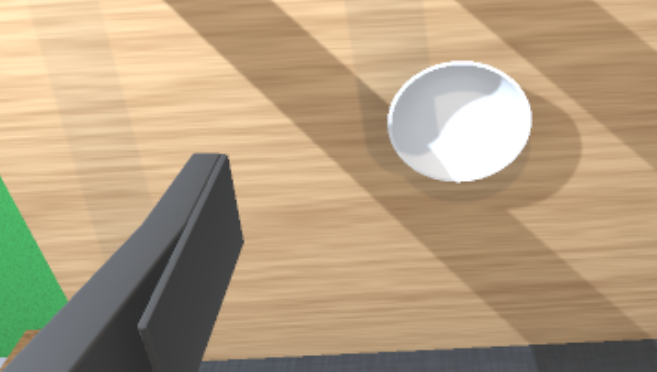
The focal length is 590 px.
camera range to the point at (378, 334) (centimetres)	65
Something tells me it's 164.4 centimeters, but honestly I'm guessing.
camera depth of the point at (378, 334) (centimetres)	65
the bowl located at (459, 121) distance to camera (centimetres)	46.6
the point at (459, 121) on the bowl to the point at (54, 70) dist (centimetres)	31.7
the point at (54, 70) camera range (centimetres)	49.3
